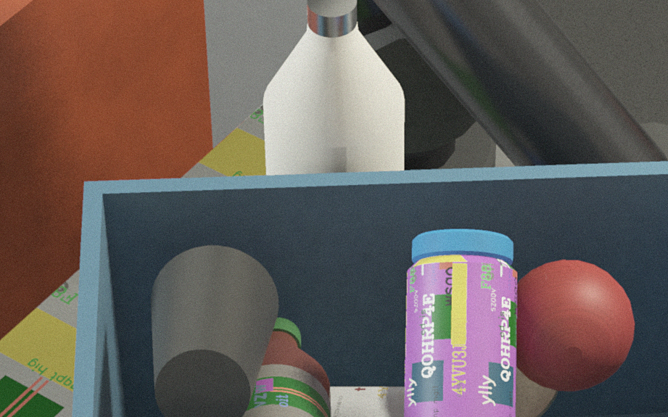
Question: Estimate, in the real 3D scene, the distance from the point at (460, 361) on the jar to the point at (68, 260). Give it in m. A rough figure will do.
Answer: 0.7

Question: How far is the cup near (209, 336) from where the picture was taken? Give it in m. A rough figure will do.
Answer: 1.4

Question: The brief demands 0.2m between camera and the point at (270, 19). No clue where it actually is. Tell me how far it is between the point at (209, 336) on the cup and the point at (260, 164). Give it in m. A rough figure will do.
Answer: 0.5

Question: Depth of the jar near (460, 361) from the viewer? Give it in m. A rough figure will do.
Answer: 1.4

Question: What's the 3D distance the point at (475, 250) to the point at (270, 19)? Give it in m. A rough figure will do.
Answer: 1.4

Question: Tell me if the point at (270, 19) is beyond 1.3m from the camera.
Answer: Yes.

